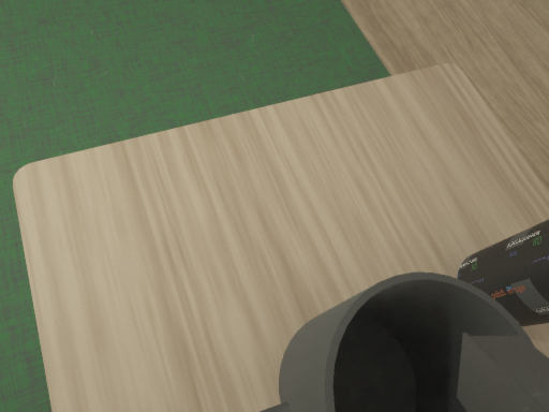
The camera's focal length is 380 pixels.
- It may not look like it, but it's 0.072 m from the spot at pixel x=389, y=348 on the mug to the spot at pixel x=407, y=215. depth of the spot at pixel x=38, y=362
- approximately 0.156 m
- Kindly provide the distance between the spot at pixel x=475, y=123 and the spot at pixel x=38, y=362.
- approximately 0.269 m
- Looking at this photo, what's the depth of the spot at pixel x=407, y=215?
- approximately 0.208 m
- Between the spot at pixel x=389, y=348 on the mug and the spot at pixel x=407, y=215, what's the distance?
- 0.072 m
